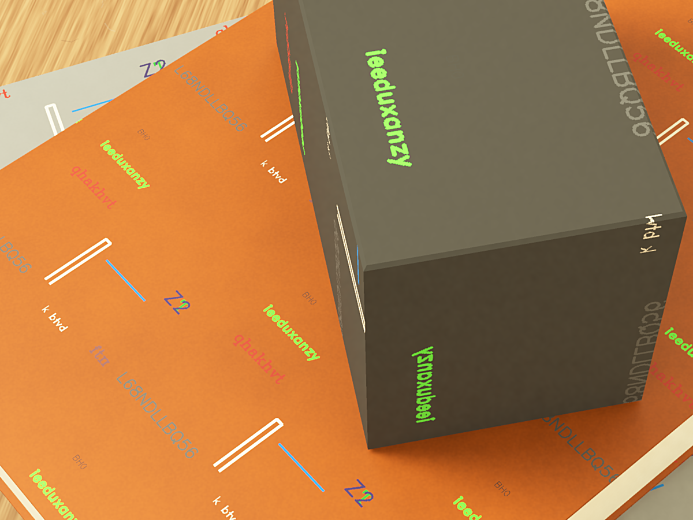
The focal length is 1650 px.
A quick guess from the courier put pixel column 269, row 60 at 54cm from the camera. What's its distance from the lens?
45.1cm
